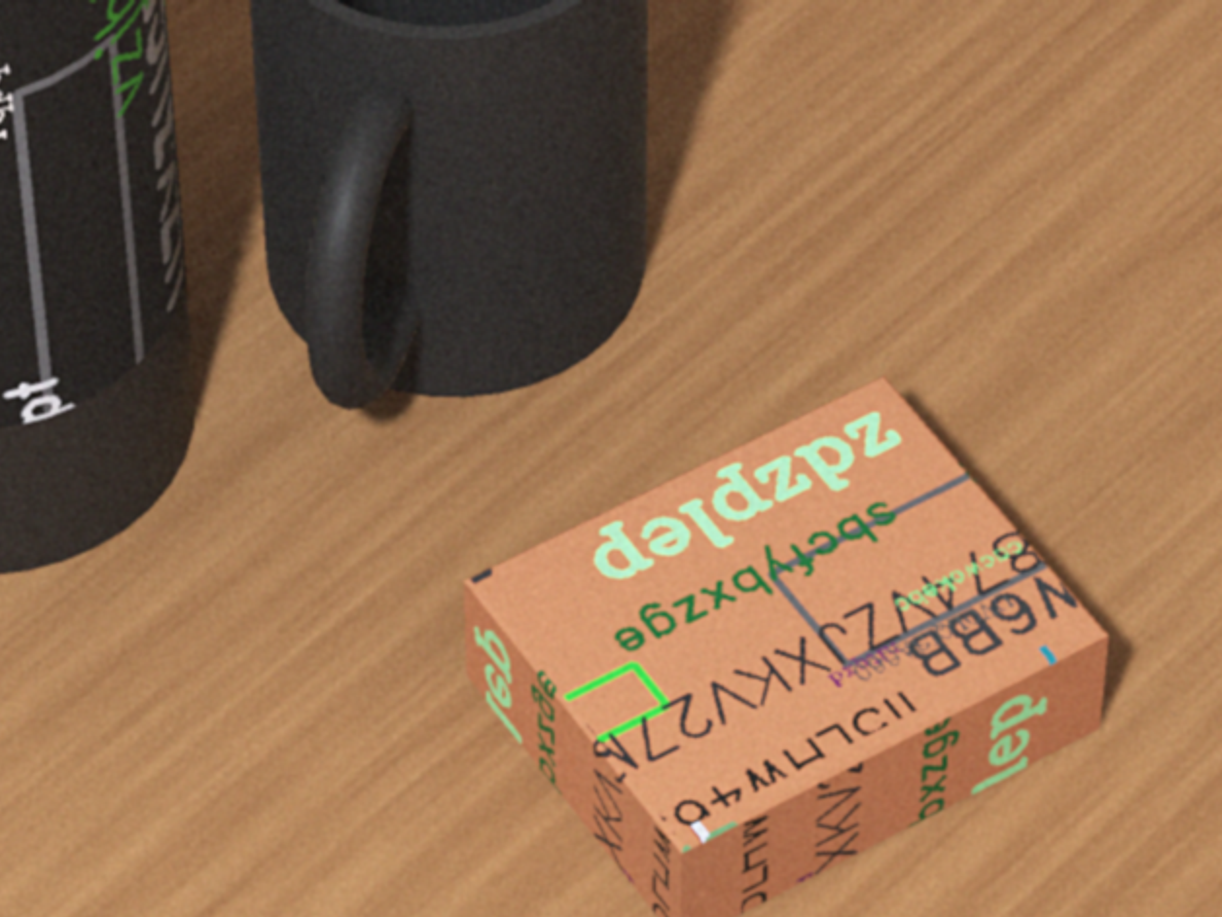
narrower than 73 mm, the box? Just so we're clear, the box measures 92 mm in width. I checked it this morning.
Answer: no
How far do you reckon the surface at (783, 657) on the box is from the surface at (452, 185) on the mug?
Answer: 104 mm
